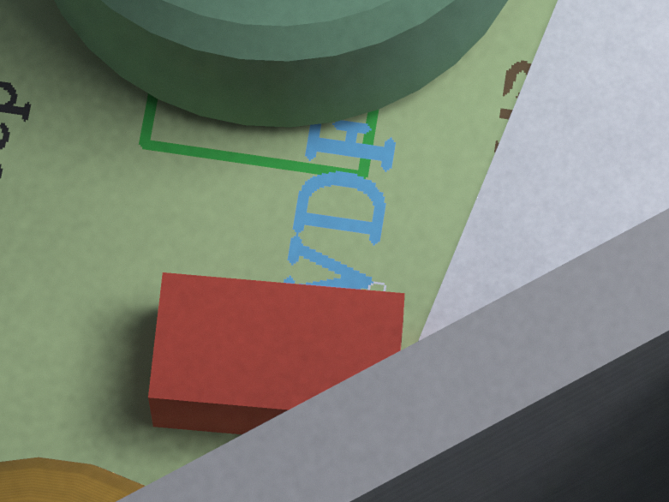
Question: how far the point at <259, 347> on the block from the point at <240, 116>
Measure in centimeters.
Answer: 4.2 cm

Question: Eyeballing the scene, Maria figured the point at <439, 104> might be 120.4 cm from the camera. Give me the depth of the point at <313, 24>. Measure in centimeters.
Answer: 52.9 cm

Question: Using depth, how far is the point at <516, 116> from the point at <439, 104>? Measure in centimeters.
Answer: 1.3 cm

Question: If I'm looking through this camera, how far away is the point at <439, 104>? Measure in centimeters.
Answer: 56.2 cm

